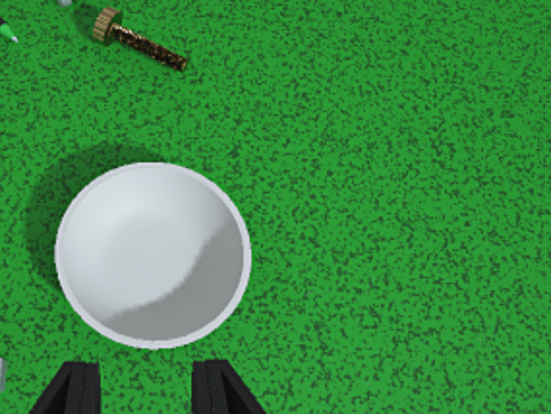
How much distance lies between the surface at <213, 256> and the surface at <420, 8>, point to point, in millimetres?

196 millimetres

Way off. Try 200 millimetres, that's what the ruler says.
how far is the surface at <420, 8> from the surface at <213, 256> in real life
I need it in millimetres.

200 millimetres

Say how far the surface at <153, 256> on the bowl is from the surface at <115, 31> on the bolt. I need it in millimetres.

122 millimetres

